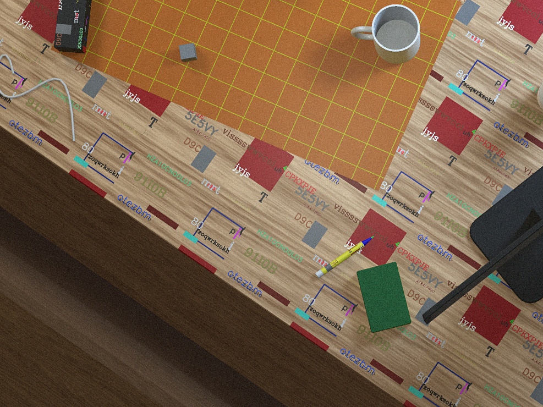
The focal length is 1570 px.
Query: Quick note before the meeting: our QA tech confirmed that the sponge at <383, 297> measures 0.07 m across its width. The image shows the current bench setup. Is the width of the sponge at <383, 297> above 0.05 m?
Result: Yes.
